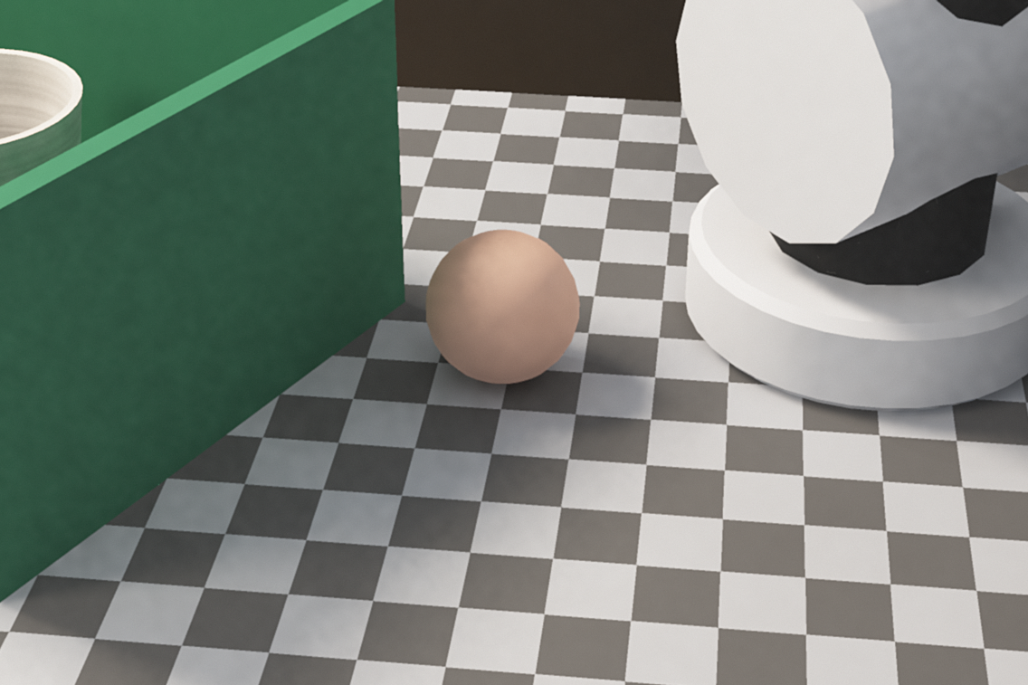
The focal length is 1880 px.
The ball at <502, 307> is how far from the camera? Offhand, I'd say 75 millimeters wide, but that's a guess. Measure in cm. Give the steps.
Actual size ≈ 5.1 cm
Endpoints: (426, 306), (578, 306)
Size in pixels = 578 − 426 = 152 px
Distance from the camera = focal length × actual size ÷ size in pixels = 1880 × 5.1 ÷ 152 = 63.1 cm
